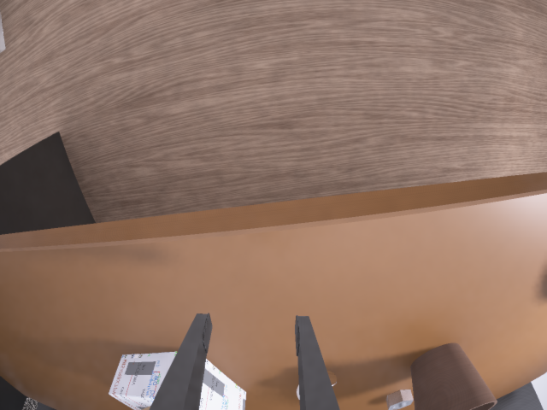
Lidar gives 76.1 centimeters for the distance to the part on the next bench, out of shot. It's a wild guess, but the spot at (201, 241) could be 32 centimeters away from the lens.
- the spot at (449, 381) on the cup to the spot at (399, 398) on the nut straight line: 11.9 centimeters
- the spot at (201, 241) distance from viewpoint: 15.7 centimeters
